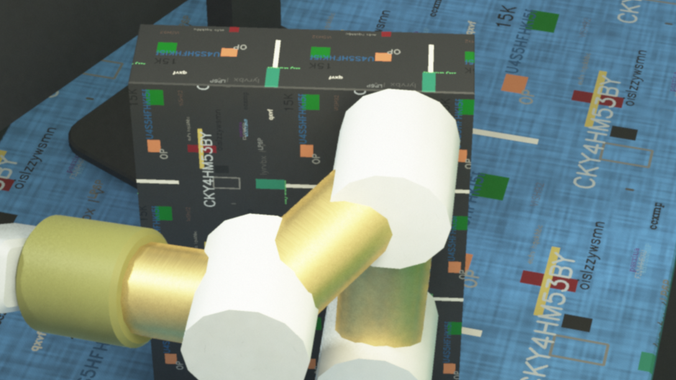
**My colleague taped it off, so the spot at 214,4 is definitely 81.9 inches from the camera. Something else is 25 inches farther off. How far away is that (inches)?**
106.9 inches

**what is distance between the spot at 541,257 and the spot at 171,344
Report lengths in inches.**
Approximately 16.4 inches

